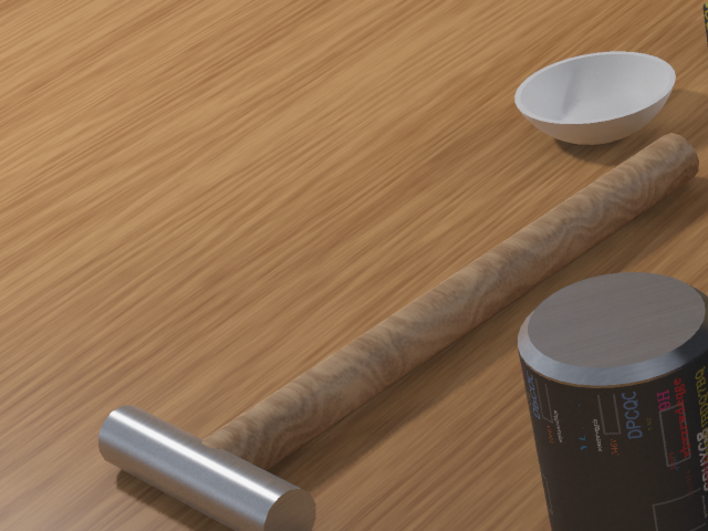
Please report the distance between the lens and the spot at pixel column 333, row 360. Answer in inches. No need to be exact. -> ~34in
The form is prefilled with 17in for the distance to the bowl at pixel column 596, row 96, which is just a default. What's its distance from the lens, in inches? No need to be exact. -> ~43in
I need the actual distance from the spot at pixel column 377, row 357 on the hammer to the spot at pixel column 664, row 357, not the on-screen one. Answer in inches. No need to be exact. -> ~10in
